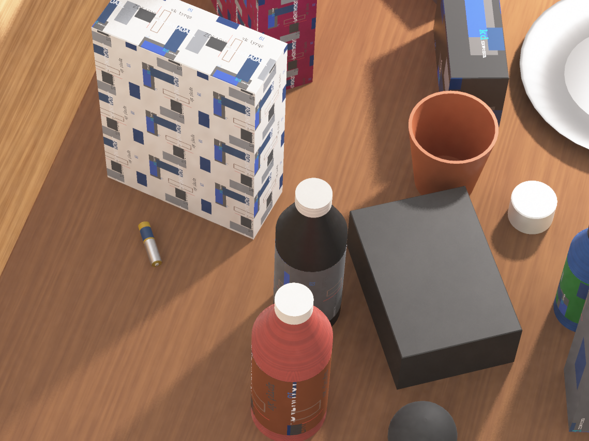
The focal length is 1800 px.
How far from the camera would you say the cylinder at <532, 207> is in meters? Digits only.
1.62
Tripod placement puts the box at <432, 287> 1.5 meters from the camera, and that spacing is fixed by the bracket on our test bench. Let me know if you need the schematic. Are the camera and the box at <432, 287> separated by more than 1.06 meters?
yes
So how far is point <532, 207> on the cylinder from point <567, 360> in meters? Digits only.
0.15
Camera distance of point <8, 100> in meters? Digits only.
1.93
